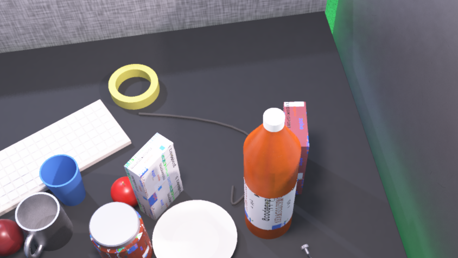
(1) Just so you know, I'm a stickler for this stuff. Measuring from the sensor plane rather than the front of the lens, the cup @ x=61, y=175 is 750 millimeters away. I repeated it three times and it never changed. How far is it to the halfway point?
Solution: 375 millimeters.
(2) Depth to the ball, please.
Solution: ~689 millimeters.
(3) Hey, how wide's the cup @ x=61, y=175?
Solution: ~70 millimeters.
